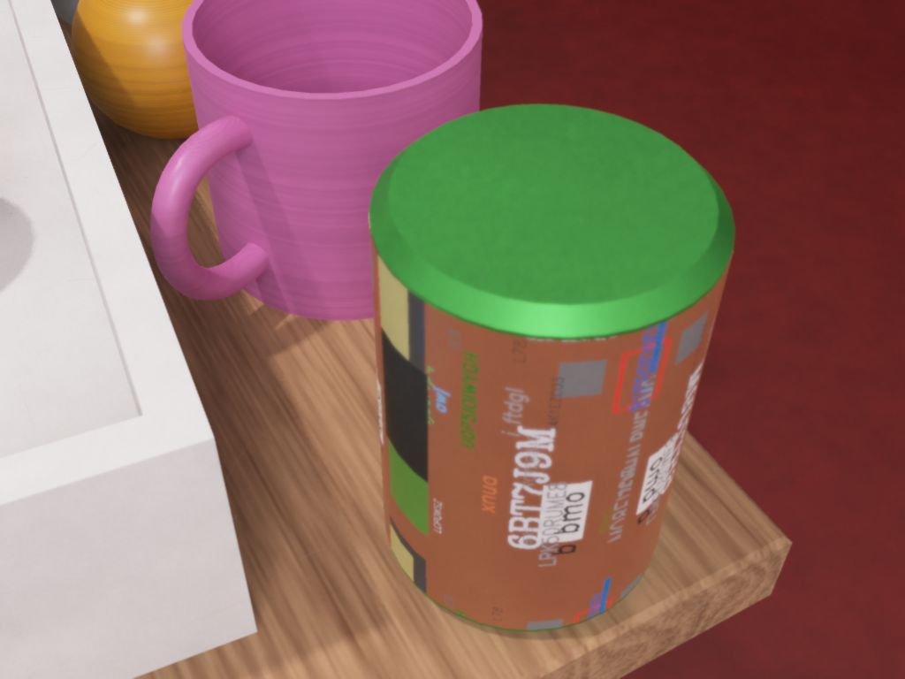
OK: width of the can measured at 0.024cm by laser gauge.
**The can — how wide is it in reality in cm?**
I think there's been a mix-up: it looks like 7cm, not 0.024cm.

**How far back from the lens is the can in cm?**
about 19.2cm

